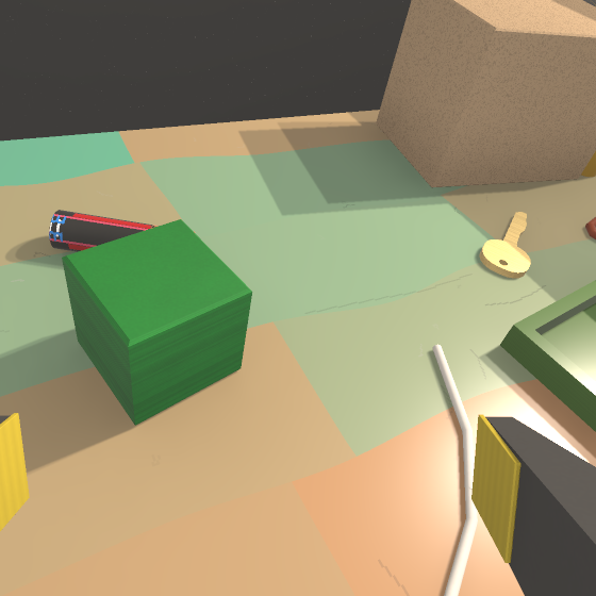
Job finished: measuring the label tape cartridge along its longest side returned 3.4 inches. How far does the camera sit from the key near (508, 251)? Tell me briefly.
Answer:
Close to 9.4 inches.
